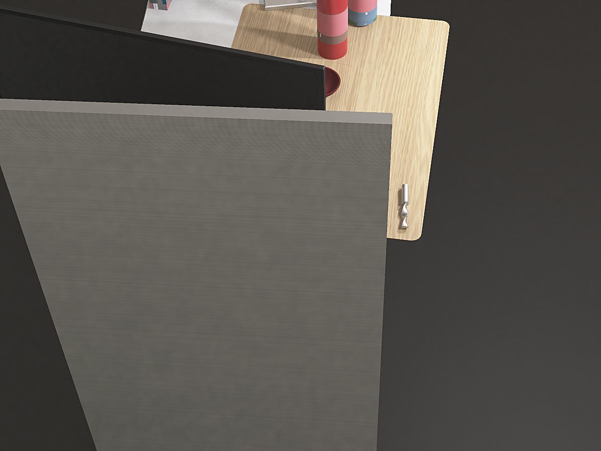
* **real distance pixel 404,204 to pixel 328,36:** 0.4 m
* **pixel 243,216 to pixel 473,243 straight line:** 1.4 m
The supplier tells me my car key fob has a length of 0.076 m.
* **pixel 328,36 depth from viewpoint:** 2.2 m
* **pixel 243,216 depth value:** 1.6 m
